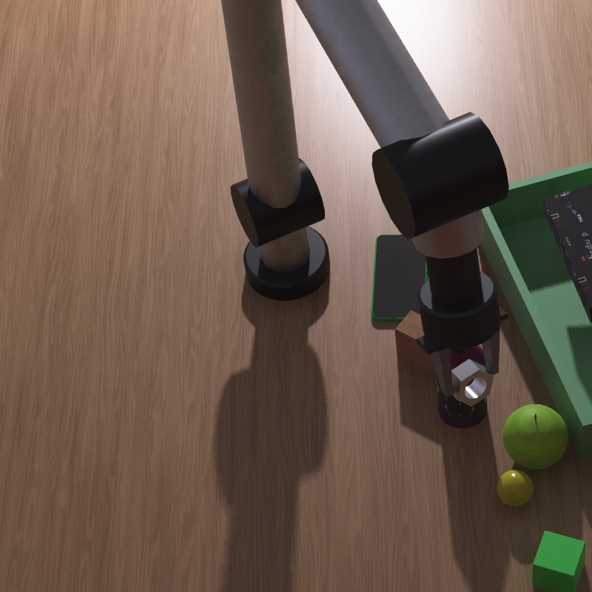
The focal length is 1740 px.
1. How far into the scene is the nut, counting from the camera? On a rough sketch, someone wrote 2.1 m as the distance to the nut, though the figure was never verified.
1.76 m.
